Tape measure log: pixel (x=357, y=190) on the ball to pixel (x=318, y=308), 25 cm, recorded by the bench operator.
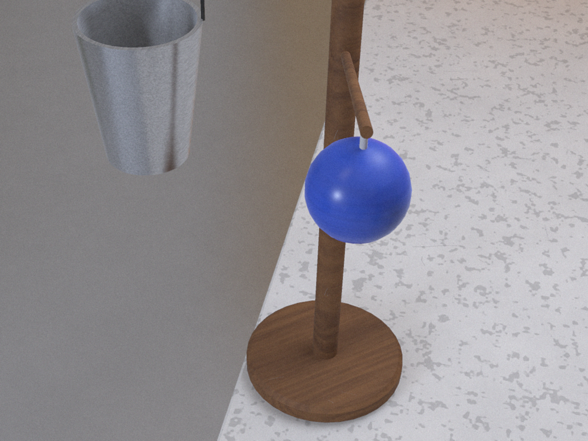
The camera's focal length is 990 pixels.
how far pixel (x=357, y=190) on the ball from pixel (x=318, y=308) 25 cm
